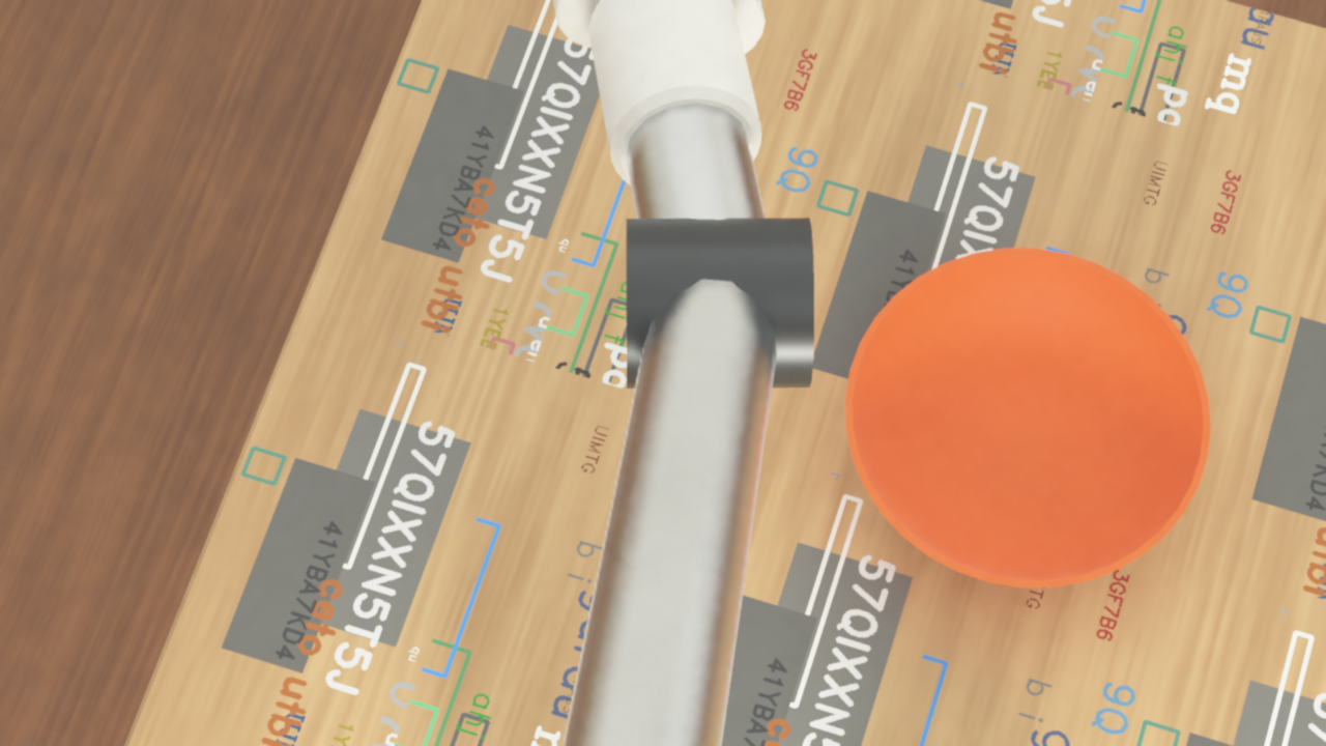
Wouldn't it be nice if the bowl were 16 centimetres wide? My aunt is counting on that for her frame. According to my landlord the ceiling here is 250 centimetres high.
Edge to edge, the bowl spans 15 centimetres.
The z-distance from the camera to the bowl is 132 centimetres.
